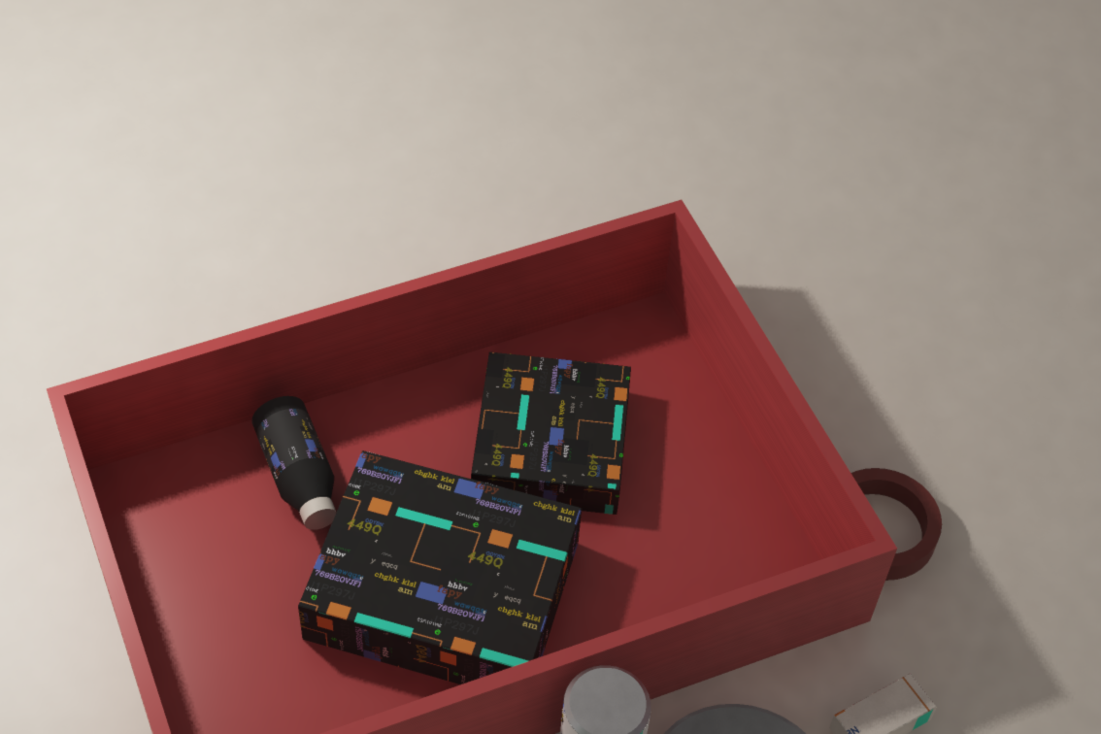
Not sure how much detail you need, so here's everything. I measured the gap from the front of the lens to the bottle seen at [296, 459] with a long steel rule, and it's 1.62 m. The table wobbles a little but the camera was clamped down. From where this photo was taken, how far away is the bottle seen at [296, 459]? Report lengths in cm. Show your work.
Distance from the camera = 162.0 cm, as given
Answer: 162.0 cm
